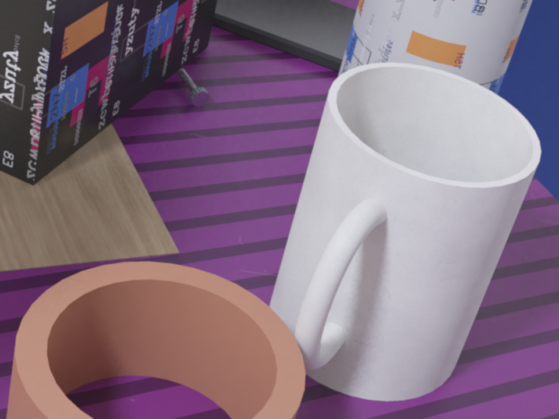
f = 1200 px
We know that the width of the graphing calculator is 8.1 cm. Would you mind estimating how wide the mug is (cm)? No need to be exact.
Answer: 8 cm
